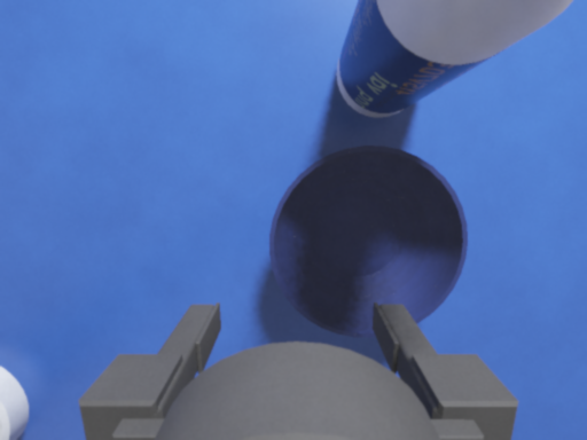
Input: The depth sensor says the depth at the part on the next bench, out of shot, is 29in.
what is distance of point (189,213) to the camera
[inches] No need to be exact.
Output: 9in
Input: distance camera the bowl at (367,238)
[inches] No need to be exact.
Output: 9in
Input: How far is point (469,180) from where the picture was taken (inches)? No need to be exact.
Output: 9in
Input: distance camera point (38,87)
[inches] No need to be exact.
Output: 8in
